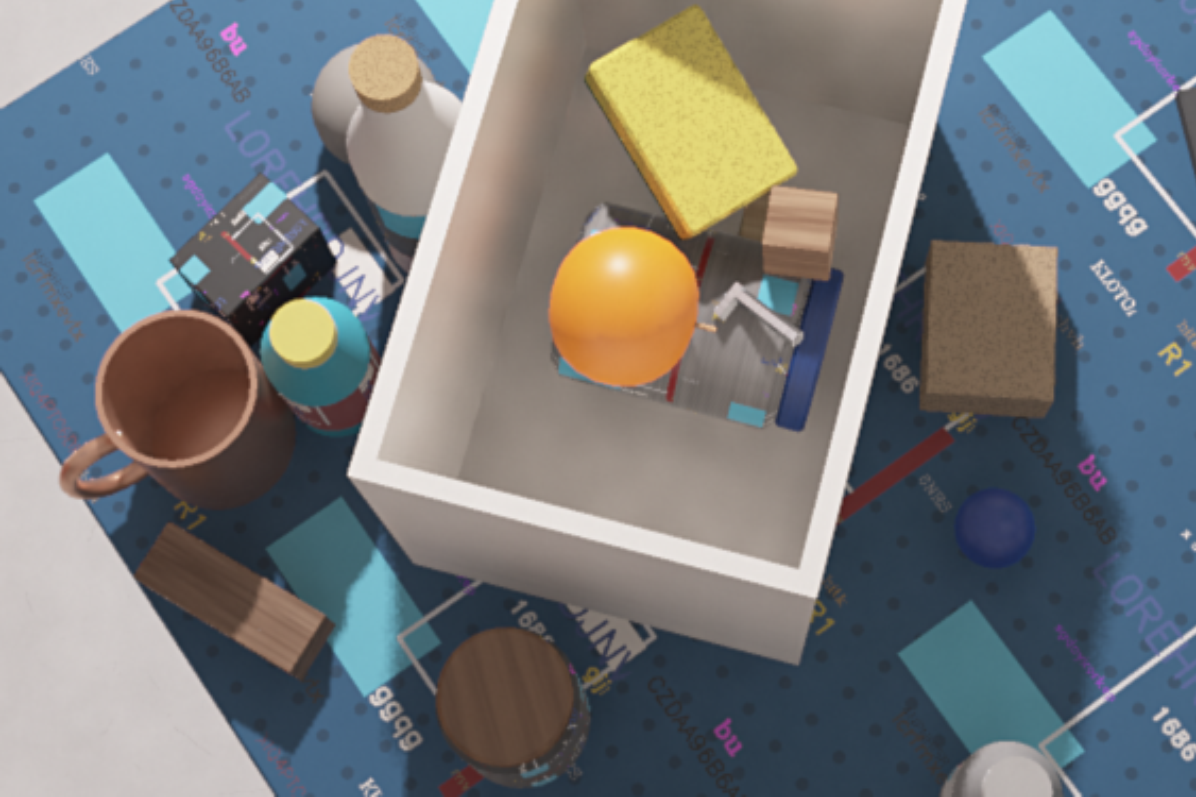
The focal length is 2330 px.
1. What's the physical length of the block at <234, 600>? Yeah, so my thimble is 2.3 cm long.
9.6 cm
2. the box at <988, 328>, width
6.6 cm
